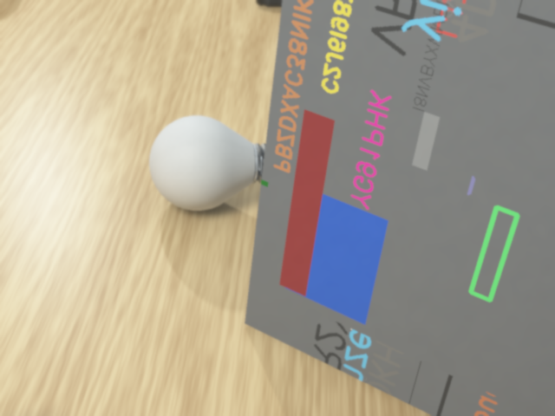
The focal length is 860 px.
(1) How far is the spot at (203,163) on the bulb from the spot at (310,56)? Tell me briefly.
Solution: That's roughly 8.4 cm.
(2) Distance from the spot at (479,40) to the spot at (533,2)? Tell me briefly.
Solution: Somewhere around 1.3 cm.
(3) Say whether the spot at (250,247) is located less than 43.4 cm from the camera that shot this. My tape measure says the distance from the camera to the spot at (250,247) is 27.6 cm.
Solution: Yes.
